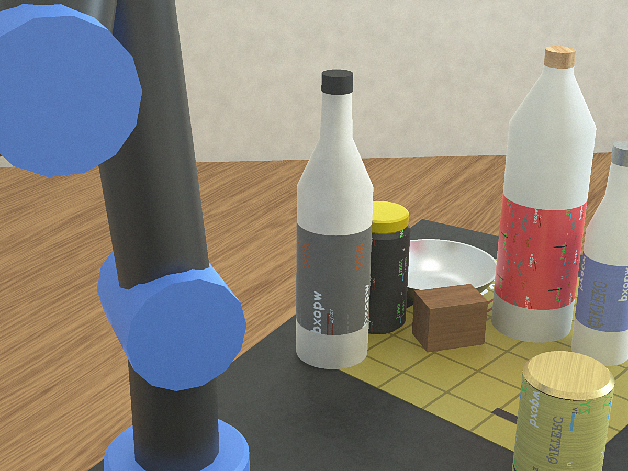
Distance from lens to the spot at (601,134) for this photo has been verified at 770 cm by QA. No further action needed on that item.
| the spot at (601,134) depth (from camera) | 770 cm |
